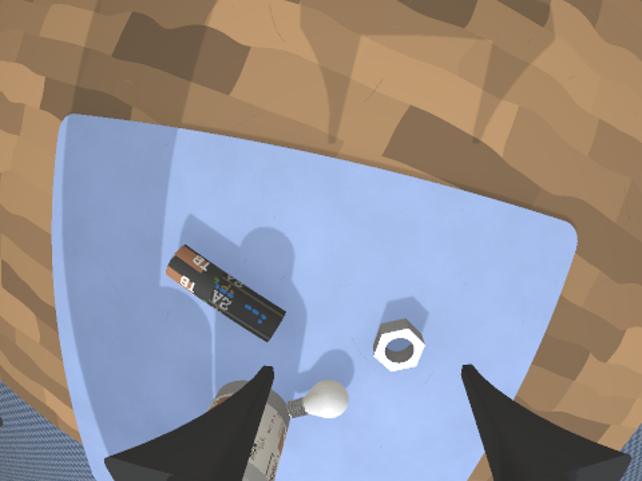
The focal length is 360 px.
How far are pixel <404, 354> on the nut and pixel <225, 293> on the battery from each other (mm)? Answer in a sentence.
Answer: Taking depth into account, pixel <404, 354> on the nut and pixel <225, 293> on the battery are 108 mm apart.
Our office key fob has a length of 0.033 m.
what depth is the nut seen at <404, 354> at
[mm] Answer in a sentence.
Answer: The nut seen at <404, 354> sits 201 mm from the camera.
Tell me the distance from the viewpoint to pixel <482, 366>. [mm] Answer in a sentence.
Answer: In camera coordinates, pixel <482, 366> has a depth of 205 mm.
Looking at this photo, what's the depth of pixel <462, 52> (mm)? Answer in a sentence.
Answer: Measured from the camera, pixel <462, 52> is 168 mm away.
